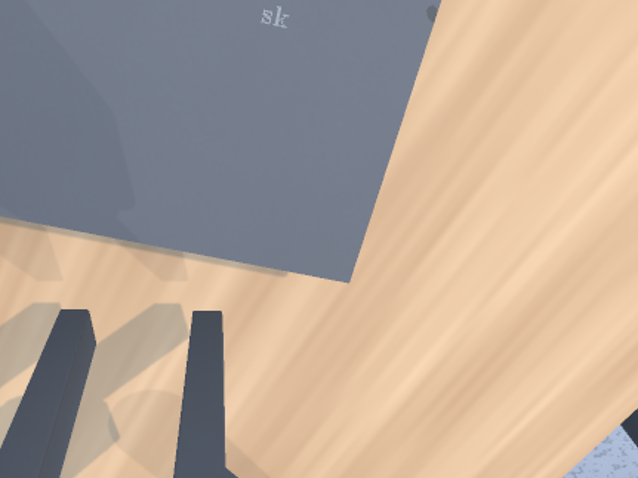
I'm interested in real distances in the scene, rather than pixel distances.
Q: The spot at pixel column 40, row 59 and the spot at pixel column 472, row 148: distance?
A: about 3.3 inches
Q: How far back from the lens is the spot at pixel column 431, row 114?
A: about 5 inches
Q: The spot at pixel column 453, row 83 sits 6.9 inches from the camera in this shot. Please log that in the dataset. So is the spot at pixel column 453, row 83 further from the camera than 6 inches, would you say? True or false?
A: true
